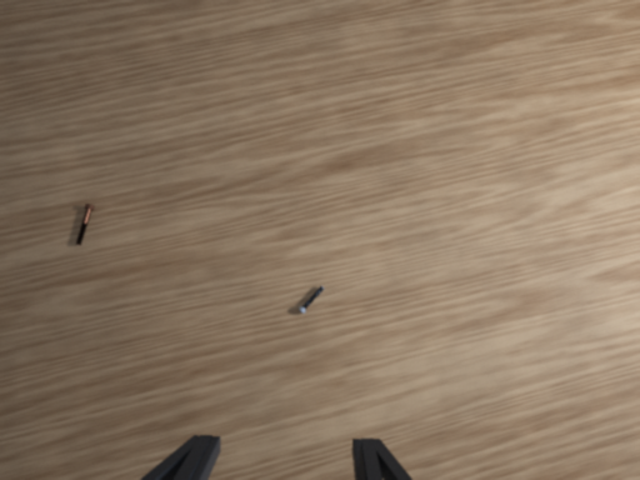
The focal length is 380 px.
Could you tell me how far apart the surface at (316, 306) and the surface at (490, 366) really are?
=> About 16.1 cm.
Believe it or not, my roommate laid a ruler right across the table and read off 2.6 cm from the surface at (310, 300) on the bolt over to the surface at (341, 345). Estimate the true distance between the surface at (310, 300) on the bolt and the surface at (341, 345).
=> 2.6 cm.
